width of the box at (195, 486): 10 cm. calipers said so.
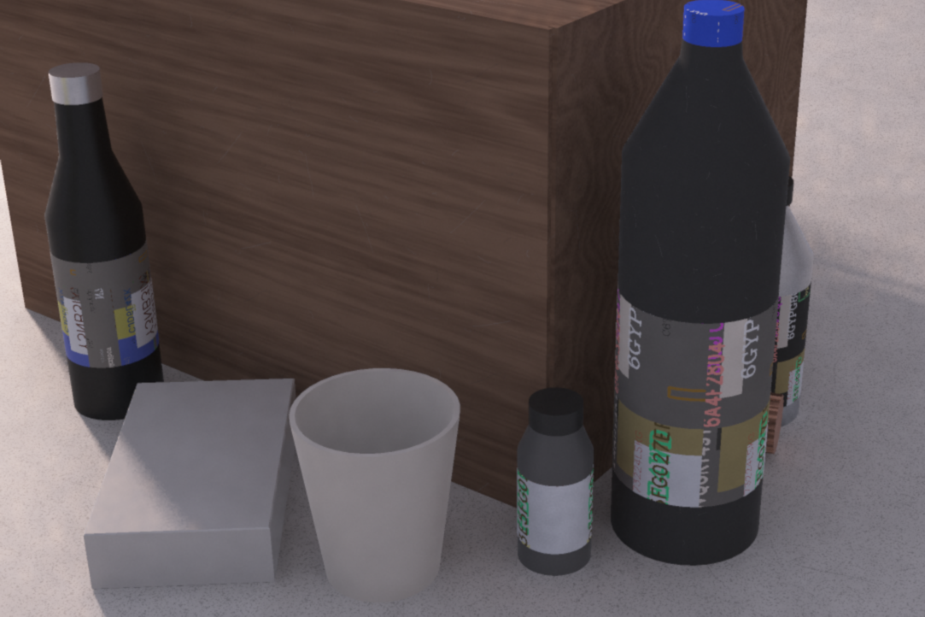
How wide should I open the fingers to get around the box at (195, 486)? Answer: 10 cm
